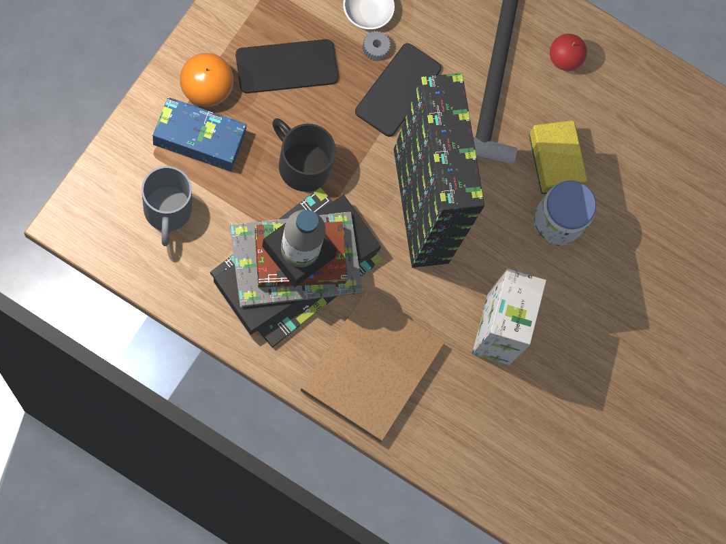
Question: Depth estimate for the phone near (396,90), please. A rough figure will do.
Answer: It's about 242 cm away.

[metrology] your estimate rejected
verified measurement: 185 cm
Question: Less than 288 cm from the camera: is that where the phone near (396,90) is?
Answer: Yes

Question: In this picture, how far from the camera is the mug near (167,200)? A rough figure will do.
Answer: The depth is 179 cm.

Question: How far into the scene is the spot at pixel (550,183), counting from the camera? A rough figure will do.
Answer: The depth is 182 cm.

